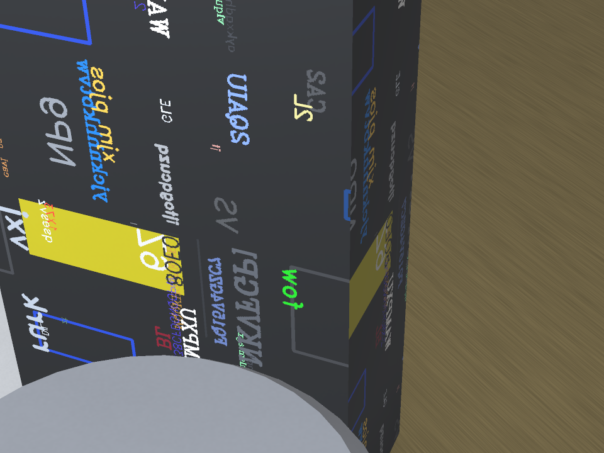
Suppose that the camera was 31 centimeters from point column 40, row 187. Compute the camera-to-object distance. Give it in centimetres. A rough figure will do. 31 centimeters
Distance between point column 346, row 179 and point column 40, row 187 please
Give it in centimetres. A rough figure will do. 9 centimeters
